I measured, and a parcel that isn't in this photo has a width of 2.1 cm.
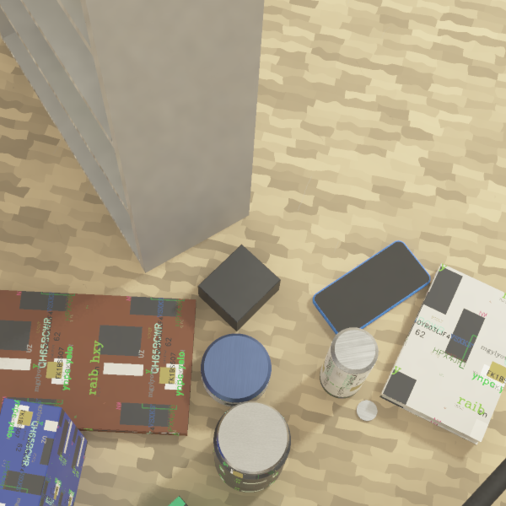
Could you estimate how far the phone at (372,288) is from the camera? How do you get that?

Actual size ≈ 7.0 cm
Edges: (356, 267), (387, 312)
Apparent size = √((387 − 356)² + (312 − 267)²) = 55 px
Focal length ≈ 950 px
Depth = focal length × actual size / apparent size = 950 × 7.0 / 55 = 120.9 cm
